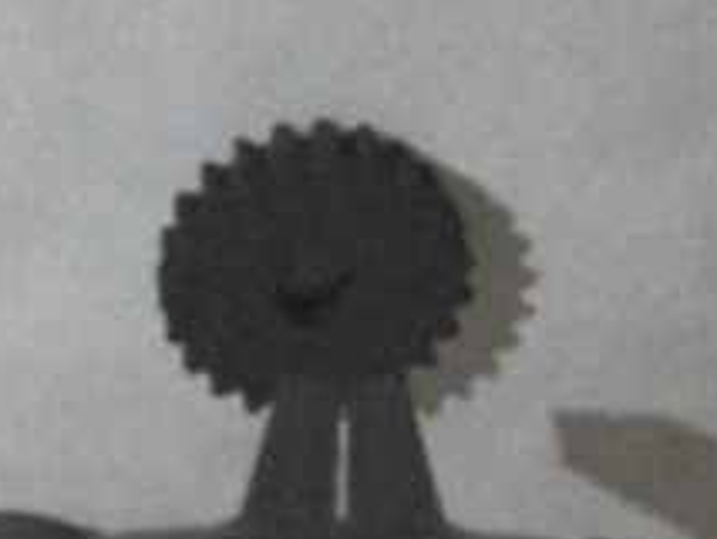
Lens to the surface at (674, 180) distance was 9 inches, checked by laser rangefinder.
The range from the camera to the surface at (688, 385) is 10 inches.
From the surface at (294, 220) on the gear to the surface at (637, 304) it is 3 inches.
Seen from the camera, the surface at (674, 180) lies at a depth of 9 inches.
